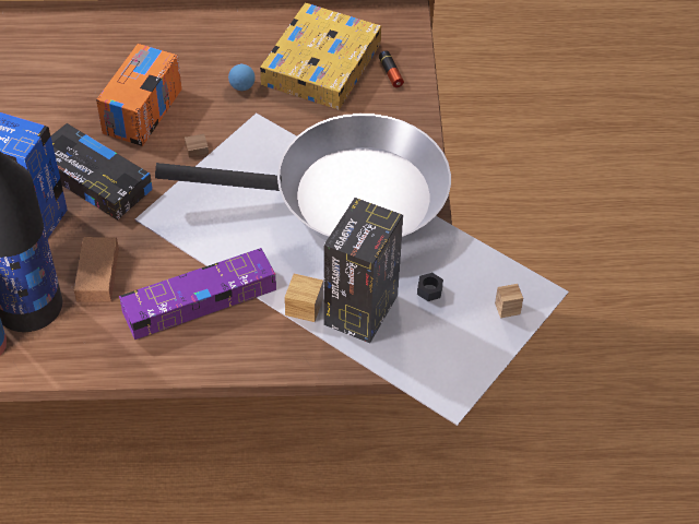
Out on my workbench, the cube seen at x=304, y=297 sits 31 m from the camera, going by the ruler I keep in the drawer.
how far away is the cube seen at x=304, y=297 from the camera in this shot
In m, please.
That 31 m doesn't fit this picture. I'd estimate 1.74 m.
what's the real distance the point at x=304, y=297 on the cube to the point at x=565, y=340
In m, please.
Roughly 1.14 m
